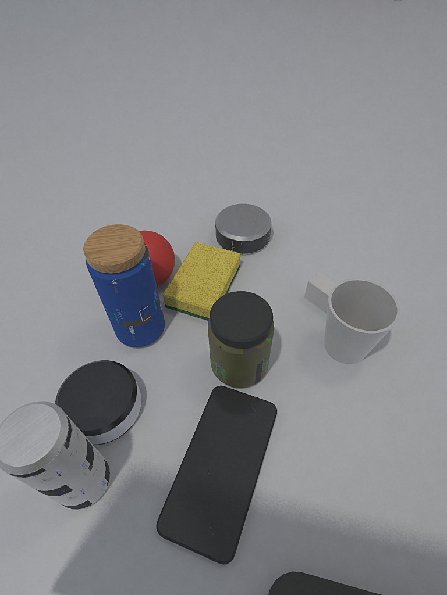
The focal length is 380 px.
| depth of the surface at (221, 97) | 907 millimeters |
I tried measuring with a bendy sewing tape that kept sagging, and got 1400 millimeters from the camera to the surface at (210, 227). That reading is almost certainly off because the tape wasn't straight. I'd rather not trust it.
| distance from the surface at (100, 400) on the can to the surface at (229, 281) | 223 millimeters |
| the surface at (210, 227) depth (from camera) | 613 millimeters |
